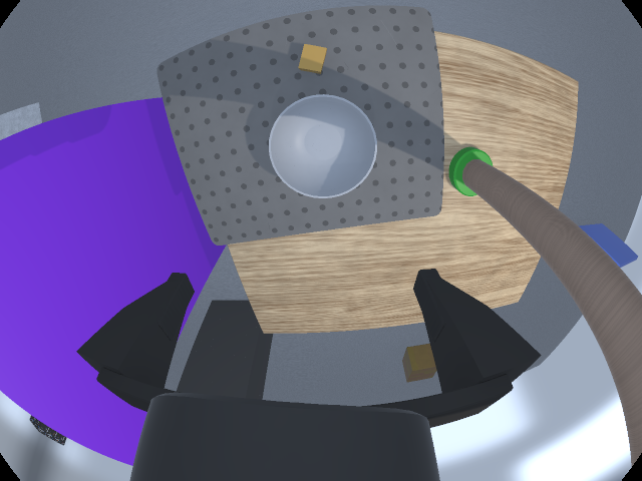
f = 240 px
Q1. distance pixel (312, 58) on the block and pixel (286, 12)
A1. 100.8 cm

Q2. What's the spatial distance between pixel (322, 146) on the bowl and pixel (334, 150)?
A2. 2 cm

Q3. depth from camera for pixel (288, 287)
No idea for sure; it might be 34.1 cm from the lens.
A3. 52.9 cm

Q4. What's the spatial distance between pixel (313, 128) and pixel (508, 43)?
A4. 151.5 cm

